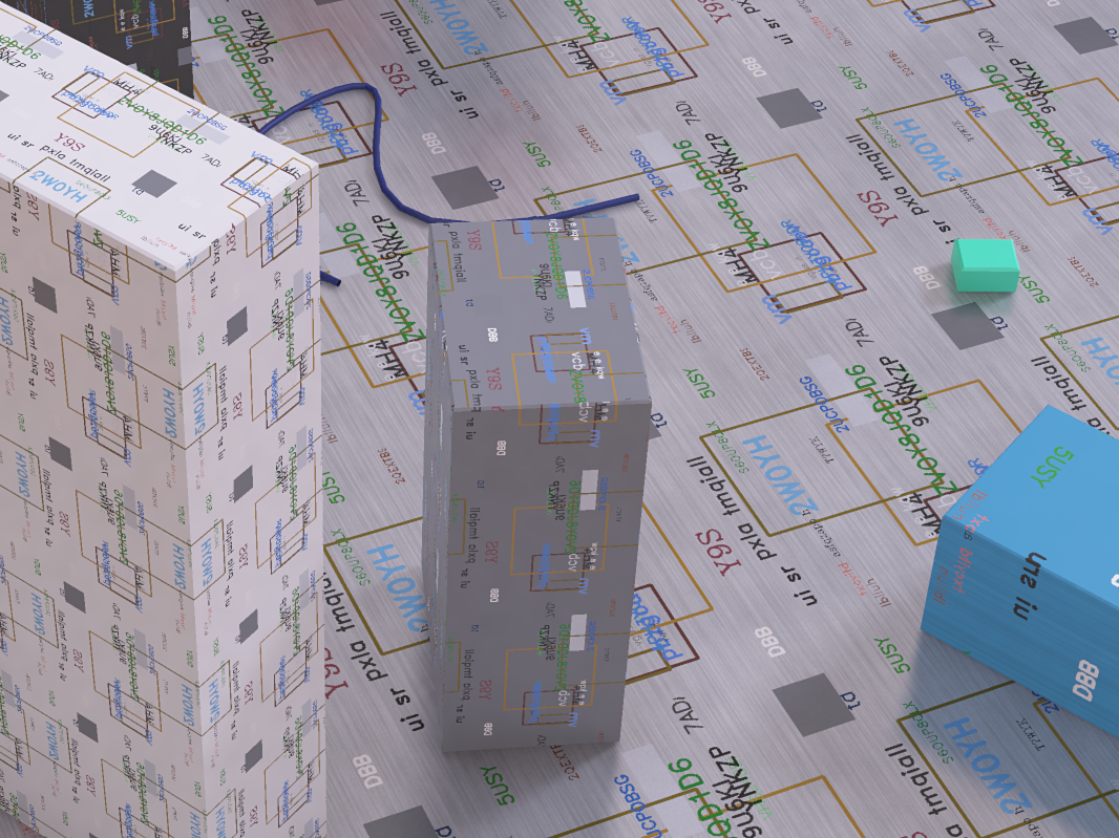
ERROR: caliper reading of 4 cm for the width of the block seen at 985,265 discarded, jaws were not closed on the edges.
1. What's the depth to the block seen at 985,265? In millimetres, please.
1182 millimeters.
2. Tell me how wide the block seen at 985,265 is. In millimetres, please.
27 millimeters.
